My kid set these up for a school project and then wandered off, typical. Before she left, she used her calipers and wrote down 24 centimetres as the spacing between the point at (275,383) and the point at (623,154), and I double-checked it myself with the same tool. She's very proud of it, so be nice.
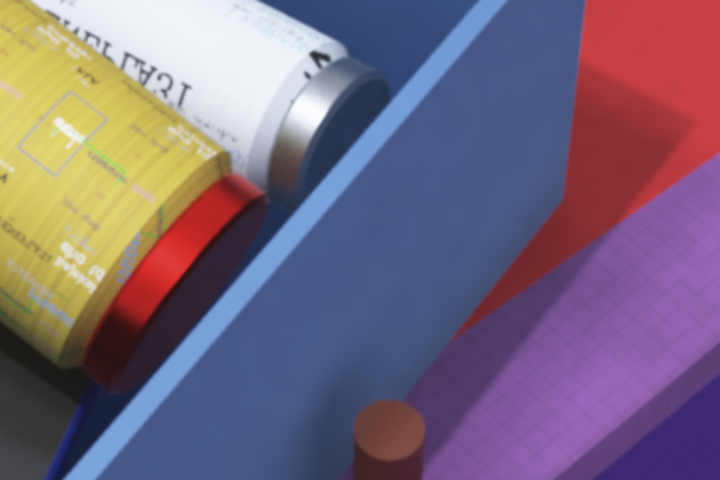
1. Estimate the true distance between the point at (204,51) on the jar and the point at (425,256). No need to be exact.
Approximately 10 centimetres
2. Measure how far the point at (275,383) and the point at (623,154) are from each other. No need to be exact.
24 centimetres
